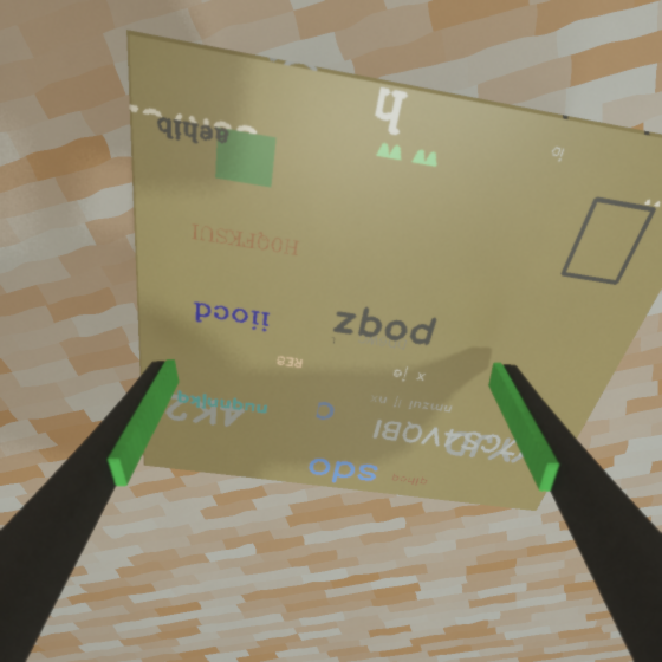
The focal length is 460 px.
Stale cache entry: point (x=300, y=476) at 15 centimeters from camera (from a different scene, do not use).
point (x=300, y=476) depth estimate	16 centimeters.
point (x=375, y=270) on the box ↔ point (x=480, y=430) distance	7 centimeters.
